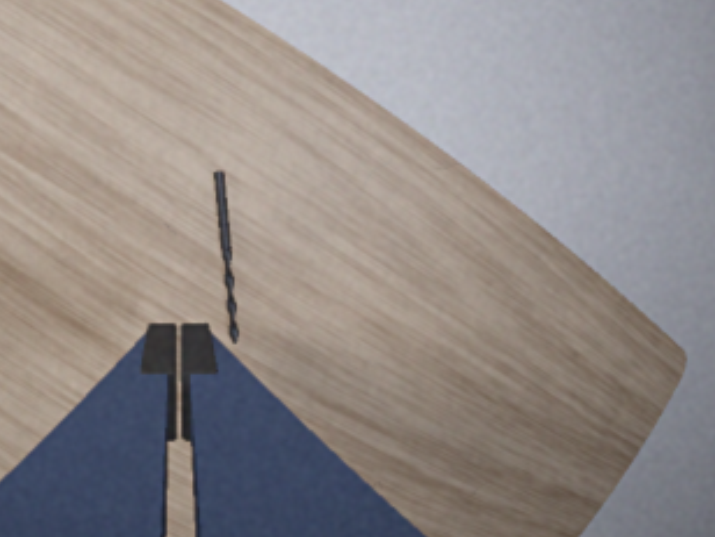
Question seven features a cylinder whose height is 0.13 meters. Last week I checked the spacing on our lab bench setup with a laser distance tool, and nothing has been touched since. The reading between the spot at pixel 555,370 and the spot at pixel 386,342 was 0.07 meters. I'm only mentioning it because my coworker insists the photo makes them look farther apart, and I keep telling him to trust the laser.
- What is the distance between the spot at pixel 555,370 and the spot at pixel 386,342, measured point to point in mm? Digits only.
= 70
